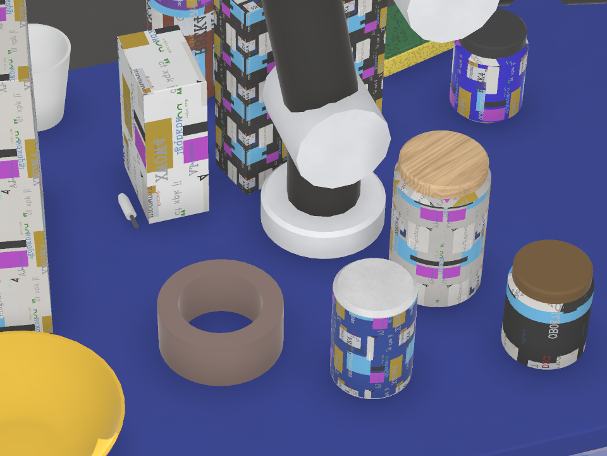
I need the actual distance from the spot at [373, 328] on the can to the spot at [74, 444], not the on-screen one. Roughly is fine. 0.3 m
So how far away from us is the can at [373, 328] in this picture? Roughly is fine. 1.8 m
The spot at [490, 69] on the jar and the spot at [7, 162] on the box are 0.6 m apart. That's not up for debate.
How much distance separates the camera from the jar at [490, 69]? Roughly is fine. 2.2 m
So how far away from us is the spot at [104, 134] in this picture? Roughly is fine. 2.3 m
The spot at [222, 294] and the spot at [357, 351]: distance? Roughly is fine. 0.2 m
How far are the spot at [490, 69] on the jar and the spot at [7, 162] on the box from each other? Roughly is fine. 0.6 m
